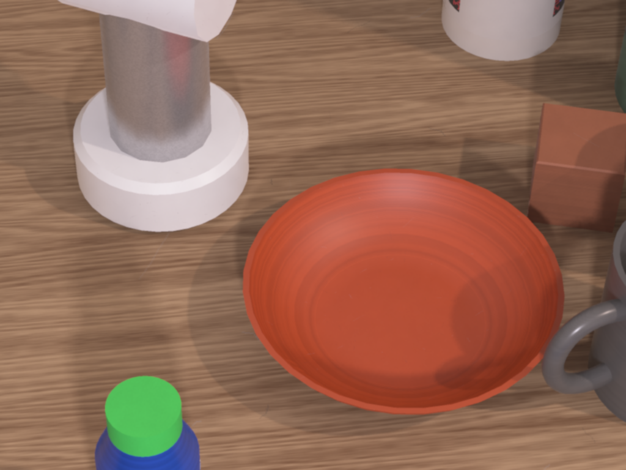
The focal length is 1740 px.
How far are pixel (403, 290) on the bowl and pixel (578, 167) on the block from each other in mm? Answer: 106
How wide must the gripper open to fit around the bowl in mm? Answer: 152
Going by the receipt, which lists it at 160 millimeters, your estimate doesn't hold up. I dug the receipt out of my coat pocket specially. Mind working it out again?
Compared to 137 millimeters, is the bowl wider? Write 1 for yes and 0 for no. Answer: 1
